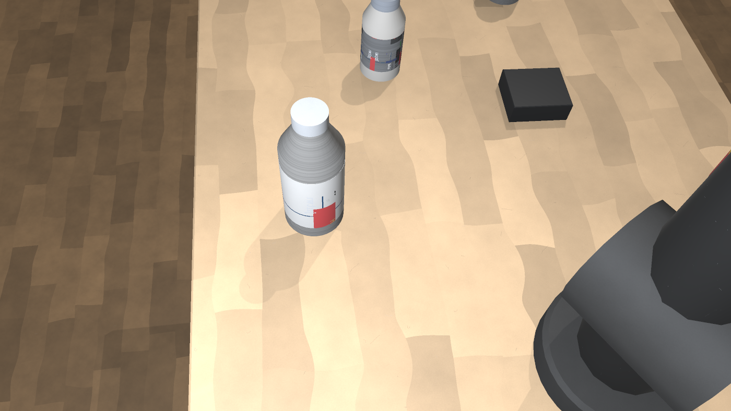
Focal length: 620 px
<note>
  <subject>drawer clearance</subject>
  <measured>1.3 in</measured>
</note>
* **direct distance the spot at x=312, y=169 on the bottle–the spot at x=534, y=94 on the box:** 11.6 in
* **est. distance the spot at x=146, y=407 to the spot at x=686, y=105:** 41.6 in
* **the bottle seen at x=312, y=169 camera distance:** 19.9 in
